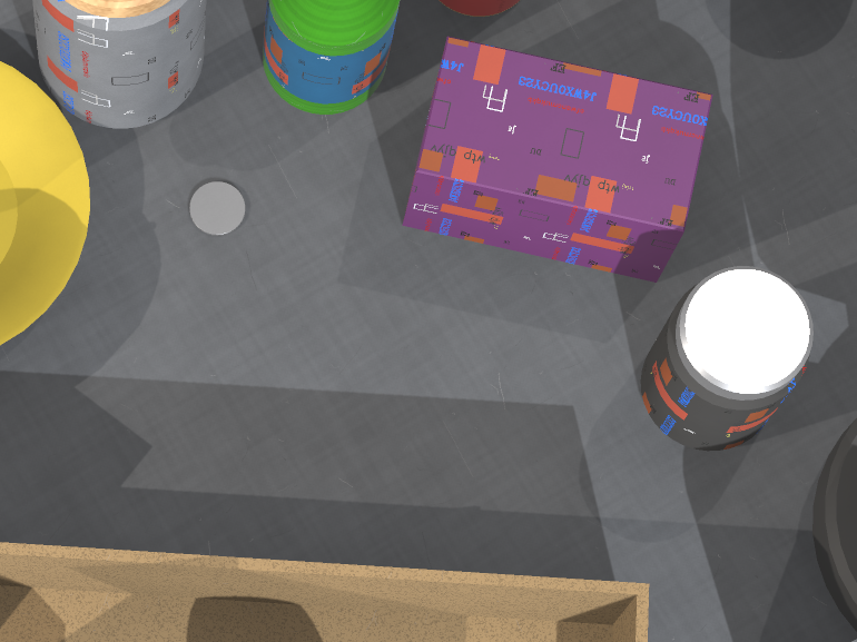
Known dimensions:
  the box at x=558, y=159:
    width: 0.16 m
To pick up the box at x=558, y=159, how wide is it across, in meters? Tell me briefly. 0.16 m, going by the figure you gave.
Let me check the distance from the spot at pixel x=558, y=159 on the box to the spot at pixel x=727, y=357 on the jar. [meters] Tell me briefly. 0.16 m
